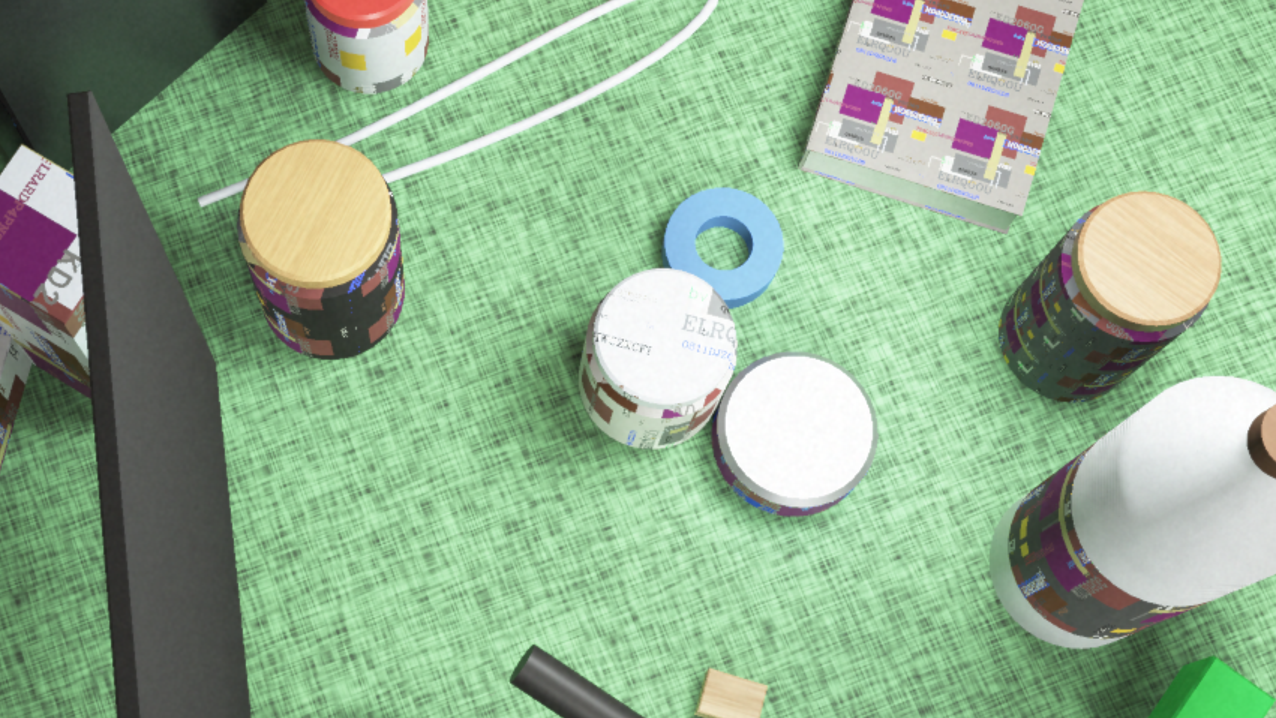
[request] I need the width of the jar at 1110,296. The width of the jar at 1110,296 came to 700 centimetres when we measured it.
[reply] I think there's been a mix-up: it looks like 7 centimetres, not 700 centimetres.
